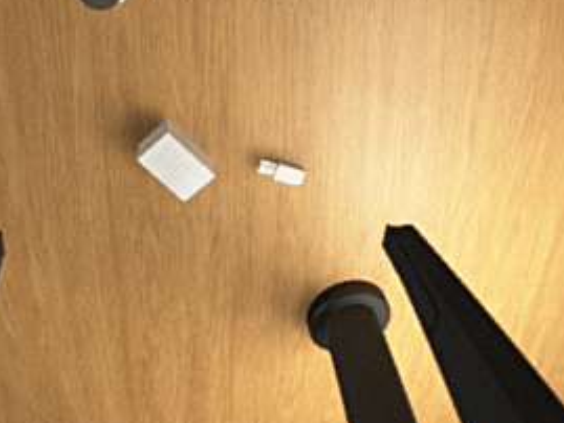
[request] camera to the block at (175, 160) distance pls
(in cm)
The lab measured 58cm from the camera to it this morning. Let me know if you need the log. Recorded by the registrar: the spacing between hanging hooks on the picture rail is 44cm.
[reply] 58cm
